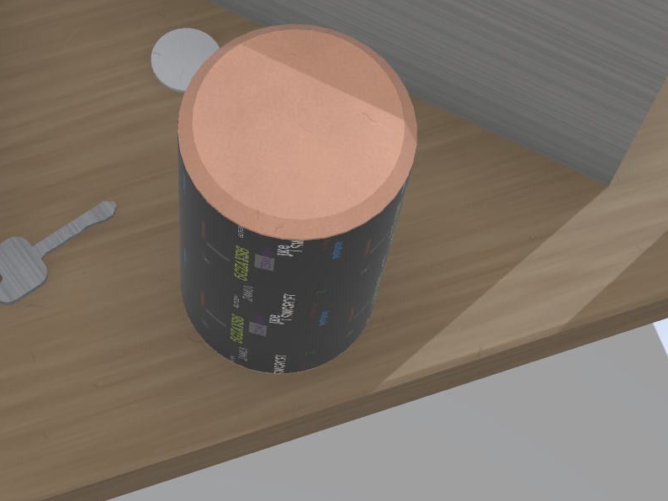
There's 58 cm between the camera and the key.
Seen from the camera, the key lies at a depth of 58 cm.
